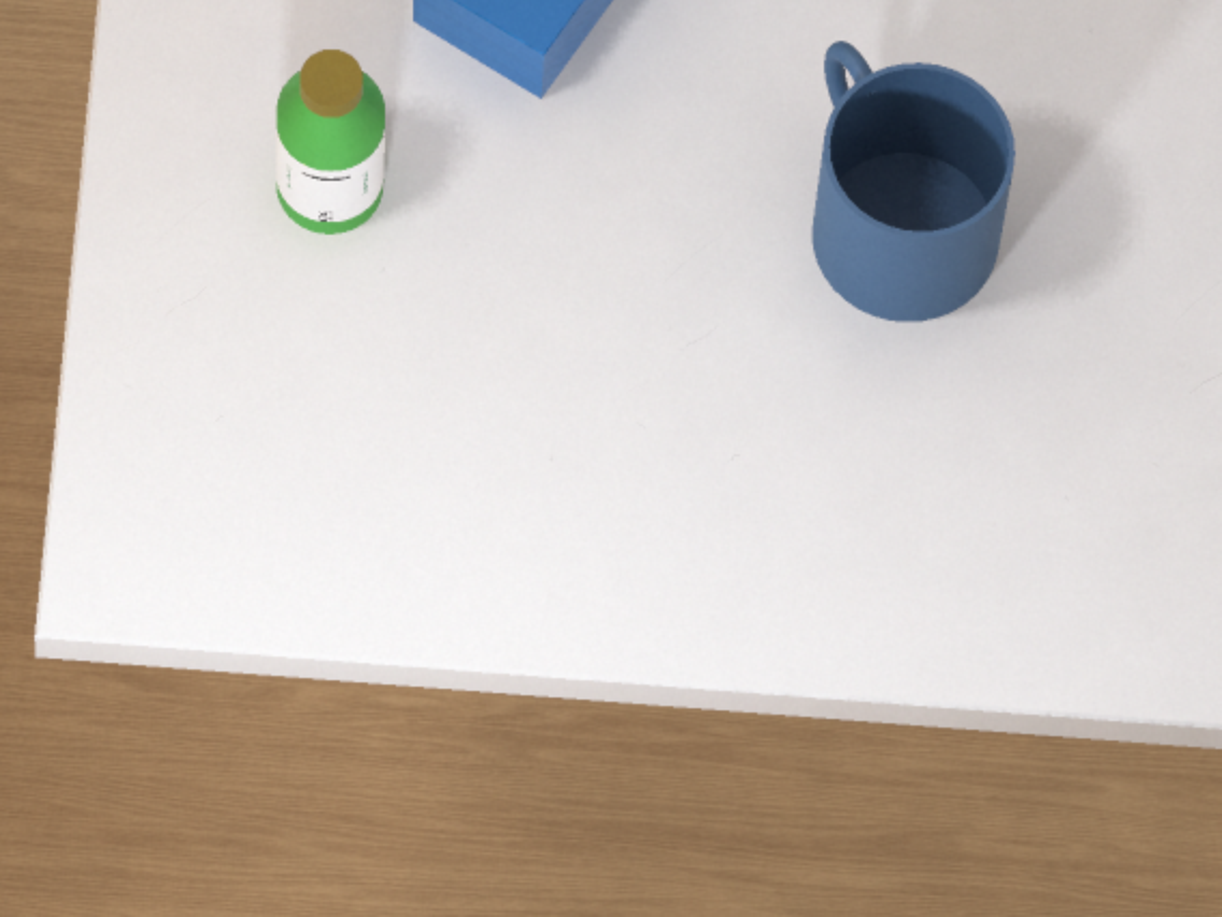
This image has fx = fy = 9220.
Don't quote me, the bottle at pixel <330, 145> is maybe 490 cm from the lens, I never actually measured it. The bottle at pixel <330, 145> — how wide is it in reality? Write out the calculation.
Depth: about 439.9 cm
Endpoints: (276, 142), (384, 142)
Size in pixels = 384 - 276 = 108 px
Actual size = depth * size in pixels / focal length = 439.9 * 108 / 9220 = 5.2 cm
